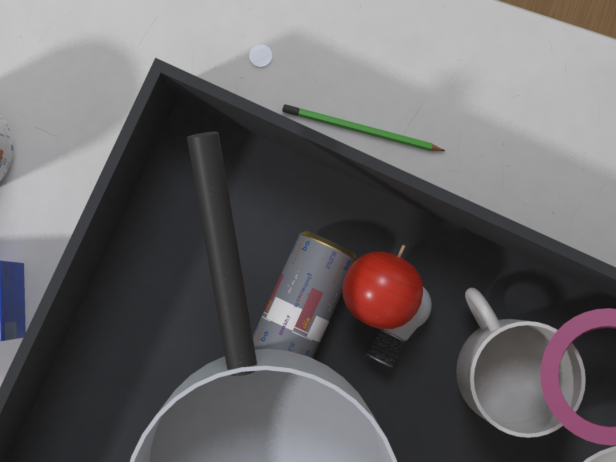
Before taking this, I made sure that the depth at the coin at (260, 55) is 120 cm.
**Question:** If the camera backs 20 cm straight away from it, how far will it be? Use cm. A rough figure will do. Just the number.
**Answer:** 140

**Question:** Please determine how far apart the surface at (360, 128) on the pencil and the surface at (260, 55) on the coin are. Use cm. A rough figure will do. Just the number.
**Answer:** 13

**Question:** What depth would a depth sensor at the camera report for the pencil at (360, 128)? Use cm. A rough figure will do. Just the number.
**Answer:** 119

